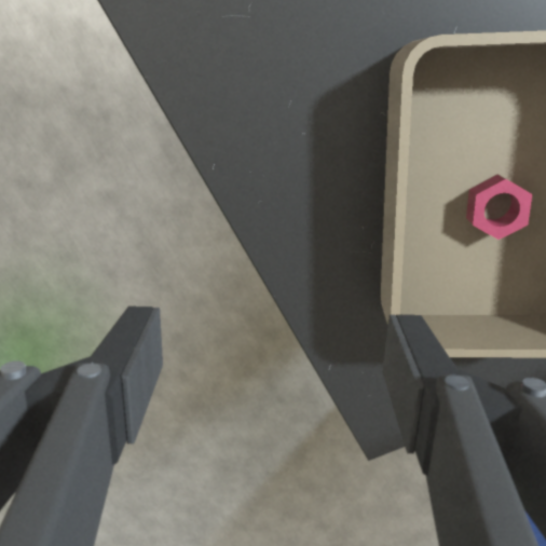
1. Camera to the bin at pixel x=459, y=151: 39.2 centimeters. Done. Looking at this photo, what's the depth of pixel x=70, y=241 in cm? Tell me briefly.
125.3 centimeters.
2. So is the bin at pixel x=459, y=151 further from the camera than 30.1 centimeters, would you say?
yes
